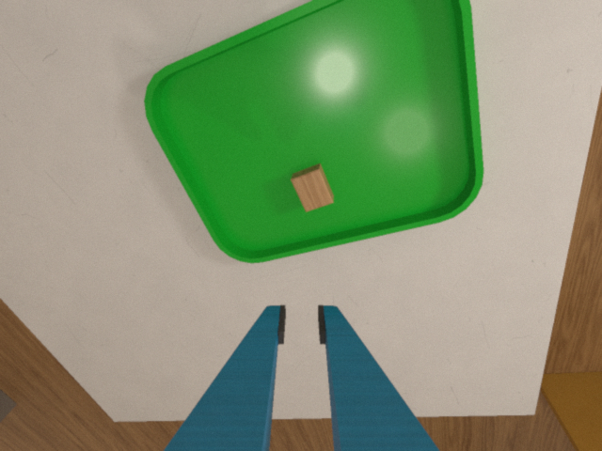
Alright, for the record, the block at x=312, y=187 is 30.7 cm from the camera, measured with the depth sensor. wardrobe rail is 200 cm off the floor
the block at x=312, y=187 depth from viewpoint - 30.7 cm
